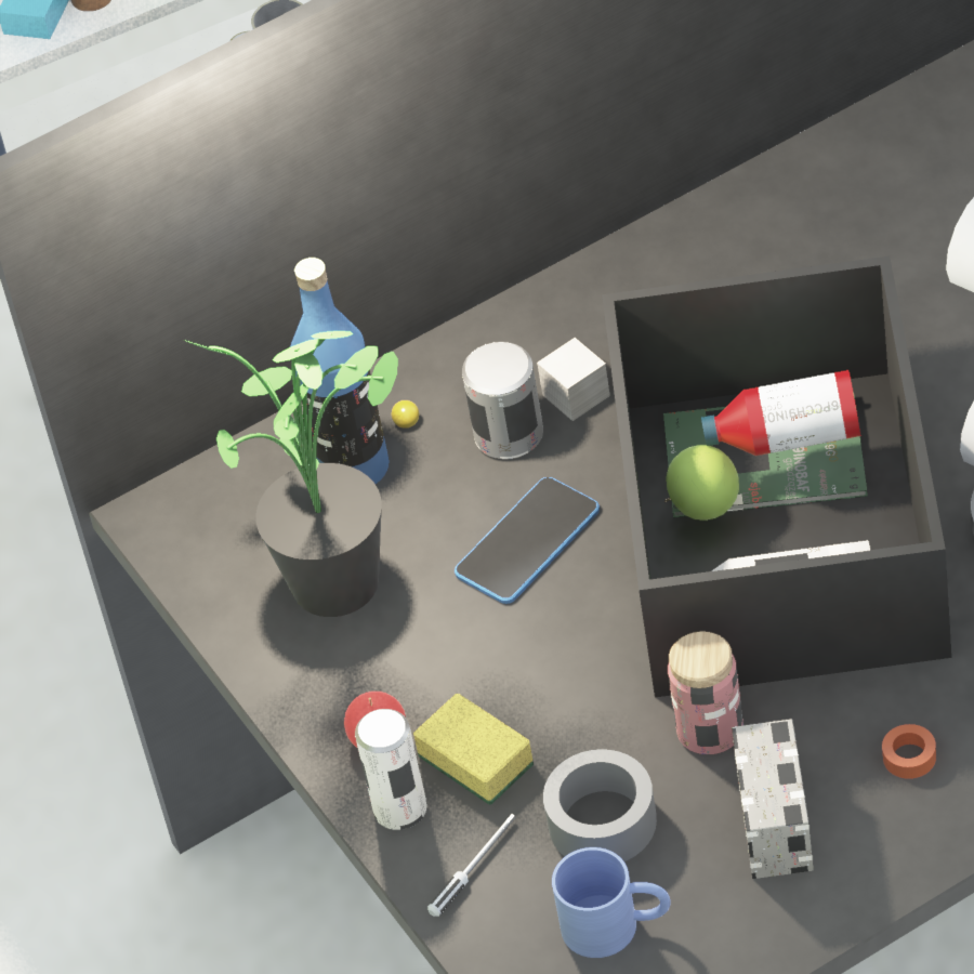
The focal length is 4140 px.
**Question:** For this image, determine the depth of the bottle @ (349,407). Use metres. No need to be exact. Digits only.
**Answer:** 4.3

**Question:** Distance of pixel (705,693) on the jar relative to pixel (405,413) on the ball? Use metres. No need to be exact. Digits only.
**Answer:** 0.6

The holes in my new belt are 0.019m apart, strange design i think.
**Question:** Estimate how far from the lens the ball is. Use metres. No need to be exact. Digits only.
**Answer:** 4.4

